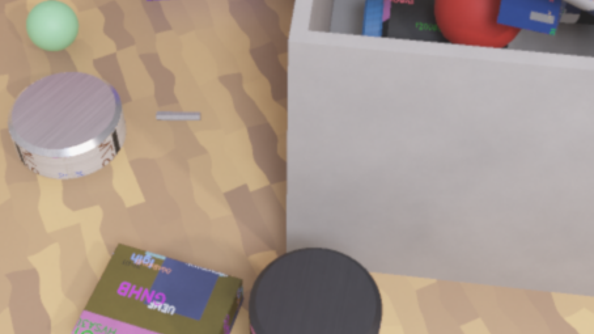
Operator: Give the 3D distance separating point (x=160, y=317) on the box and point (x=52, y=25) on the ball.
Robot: Straight line: 0.281 metres.
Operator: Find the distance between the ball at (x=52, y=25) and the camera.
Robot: Depth: 0.728 metres.
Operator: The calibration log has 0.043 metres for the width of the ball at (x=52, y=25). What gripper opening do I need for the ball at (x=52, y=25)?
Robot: 0.043 metres
